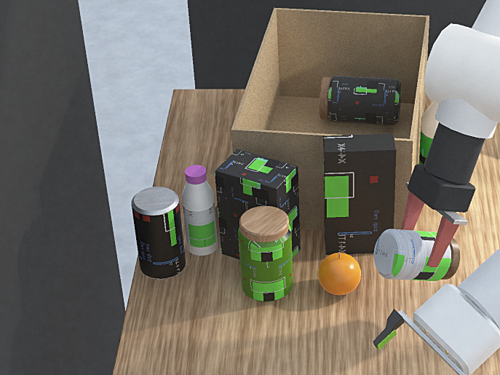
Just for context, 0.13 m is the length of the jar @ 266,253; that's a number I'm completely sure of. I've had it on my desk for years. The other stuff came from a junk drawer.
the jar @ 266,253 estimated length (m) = 0.13
